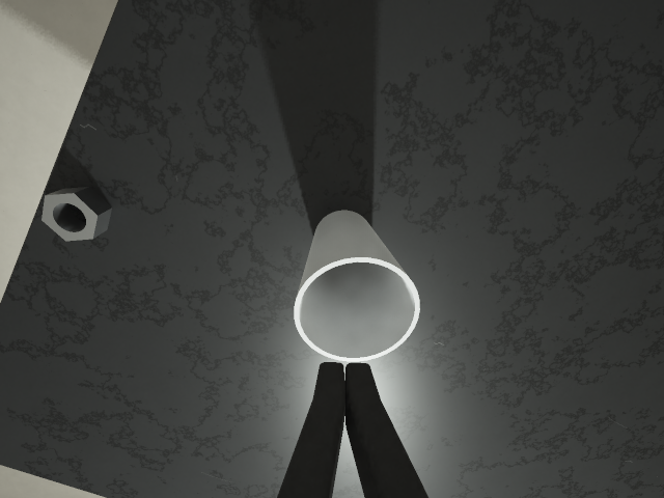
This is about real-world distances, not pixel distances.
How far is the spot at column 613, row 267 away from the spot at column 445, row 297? 16.6 cm
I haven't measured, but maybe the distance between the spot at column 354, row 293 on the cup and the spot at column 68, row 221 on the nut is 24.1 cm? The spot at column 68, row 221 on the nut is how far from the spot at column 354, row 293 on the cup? 24.3 cm
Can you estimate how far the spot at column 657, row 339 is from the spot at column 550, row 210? 22.8 cm
